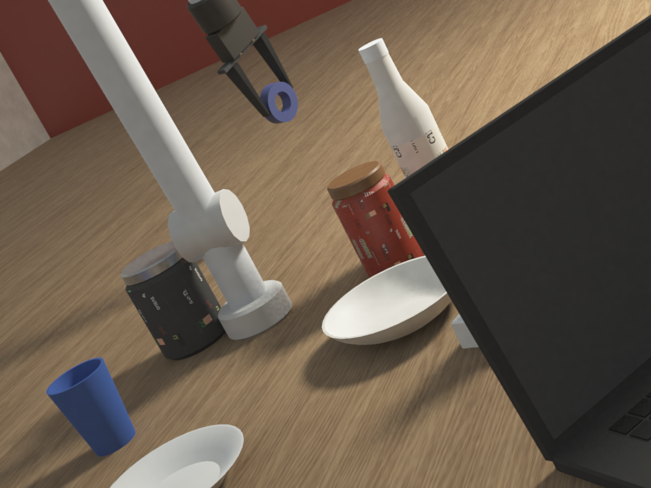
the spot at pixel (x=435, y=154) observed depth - 121.4 centimetres.
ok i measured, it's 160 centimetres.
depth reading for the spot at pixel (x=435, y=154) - 160 centimetres.
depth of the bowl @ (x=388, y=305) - 143.7 centimetres.
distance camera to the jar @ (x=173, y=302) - 161.6 centimetres.
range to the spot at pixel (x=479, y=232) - 90.5 centimetres.
